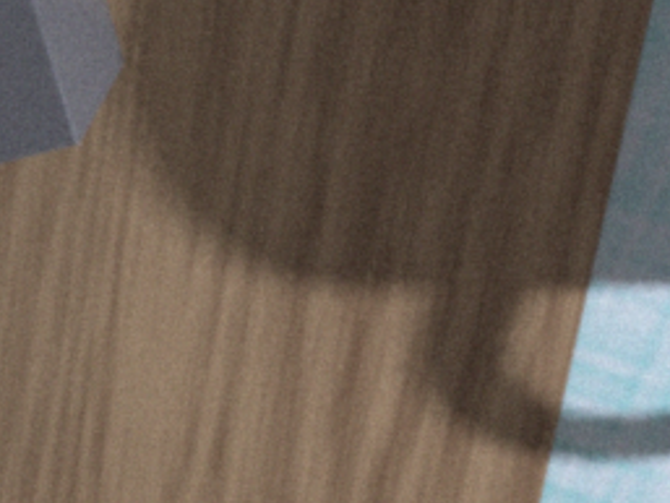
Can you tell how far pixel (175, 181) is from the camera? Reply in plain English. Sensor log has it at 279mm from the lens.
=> That's 279mm.
